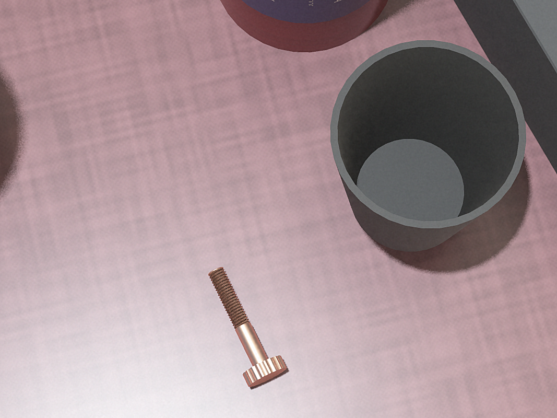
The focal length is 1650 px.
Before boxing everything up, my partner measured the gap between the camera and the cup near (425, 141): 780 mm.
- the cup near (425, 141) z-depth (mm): 780
